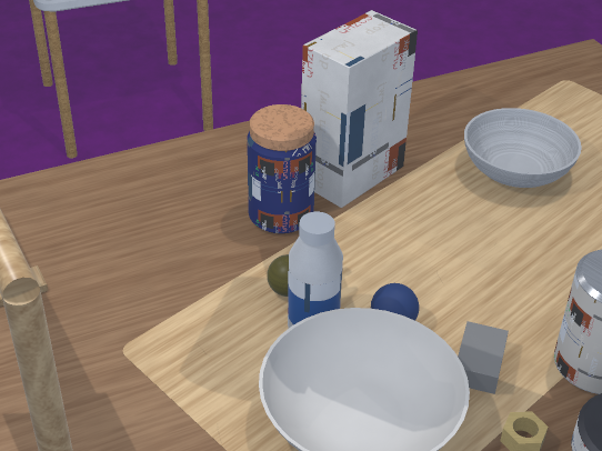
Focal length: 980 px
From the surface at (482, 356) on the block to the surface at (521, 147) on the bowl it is 35.1 cm.
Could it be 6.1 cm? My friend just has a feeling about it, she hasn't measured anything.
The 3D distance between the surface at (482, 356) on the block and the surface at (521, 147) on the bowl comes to 35.1 cm.
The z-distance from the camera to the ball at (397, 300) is 88 cm.
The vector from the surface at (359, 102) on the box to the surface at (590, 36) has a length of 242.3 cm.
